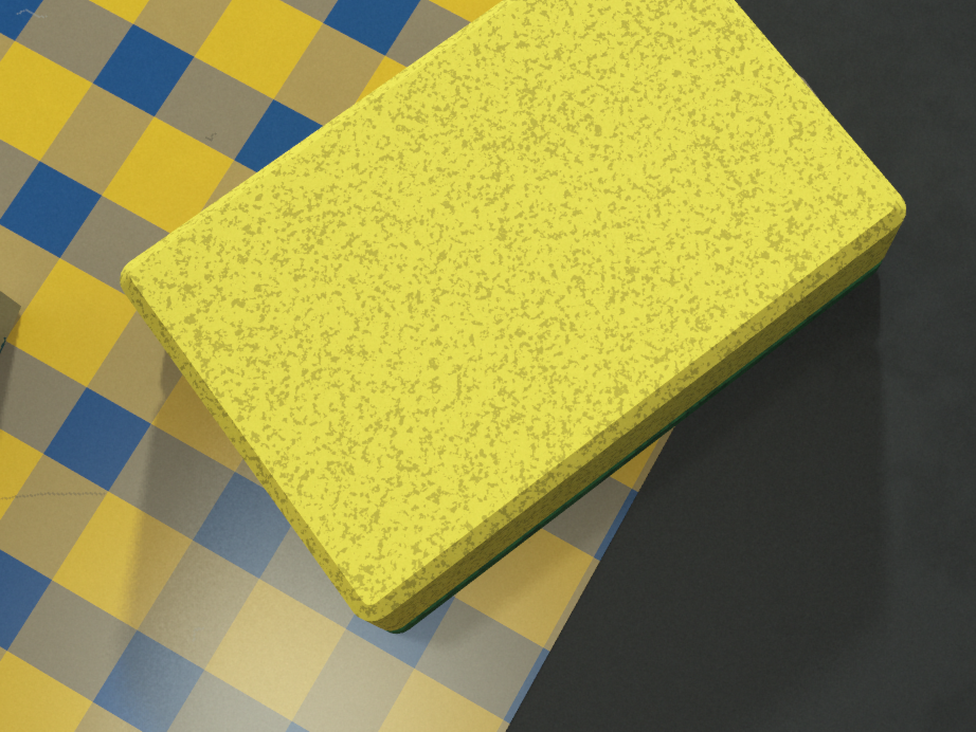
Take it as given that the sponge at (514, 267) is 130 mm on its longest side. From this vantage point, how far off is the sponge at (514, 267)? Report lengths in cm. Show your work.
Real span ≈ 13.0 cm (from the question)
Endpoints: (245, 462), (793, 70)
Span in pixels = √((793 - 245)² + (462 - 70)²) = 674 px
Focal length ≈ 1770 px
Distance = focal length · real span / span in pixels = 1770 · 13.0 / 674 = 34.1 cm
